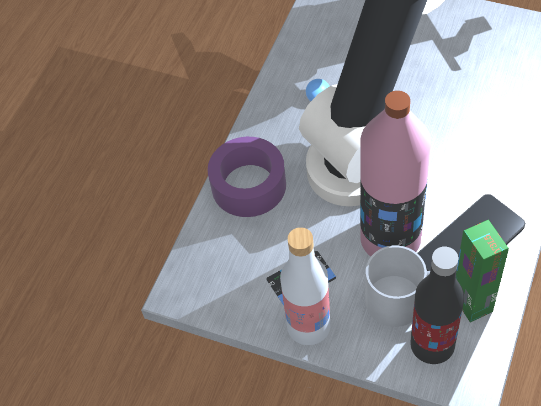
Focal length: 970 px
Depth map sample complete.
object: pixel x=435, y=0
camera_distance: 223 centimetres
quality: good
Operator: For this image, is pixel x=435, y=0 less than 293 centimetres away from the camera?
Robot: Yep.
